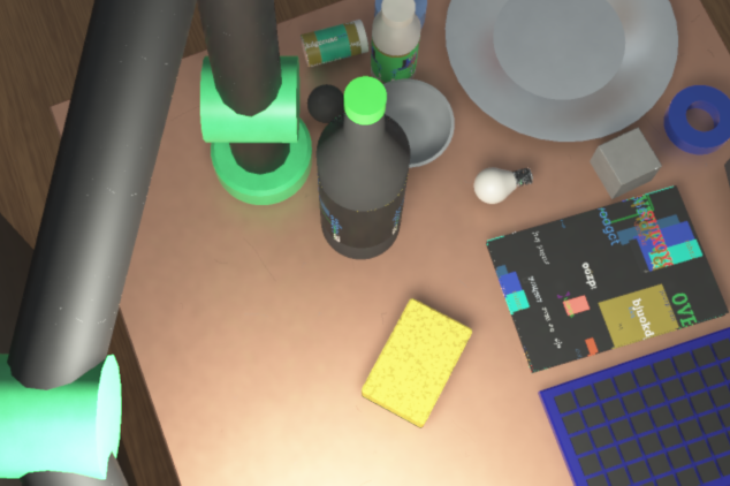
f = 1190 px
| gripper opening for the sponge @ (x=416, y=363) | 6.3 centimetres |
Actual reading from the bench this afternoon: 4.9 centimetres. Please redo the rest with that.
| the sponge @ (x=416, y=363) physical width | 4.9 centimetres |
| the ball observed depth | 88.3 centimetres |
